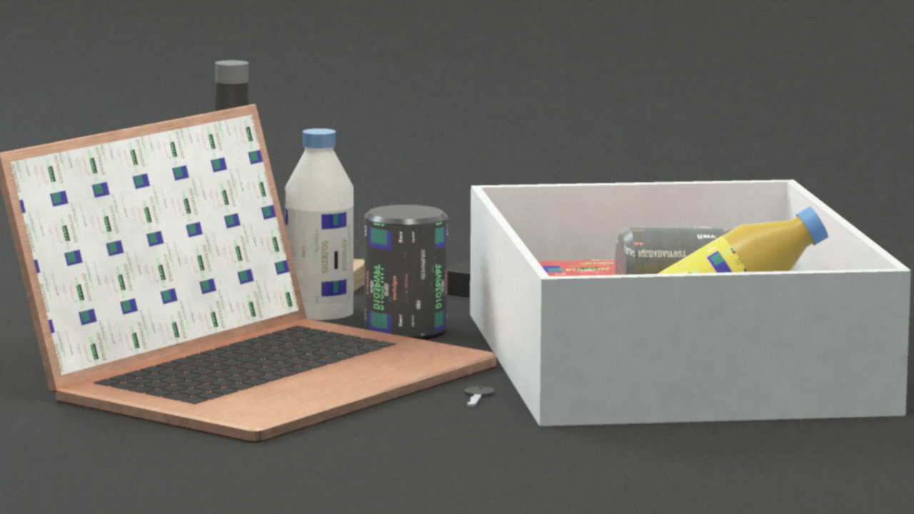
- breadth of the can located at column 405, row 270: 0.07 m
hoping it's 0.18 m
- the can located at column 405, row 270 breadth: 0.07 m
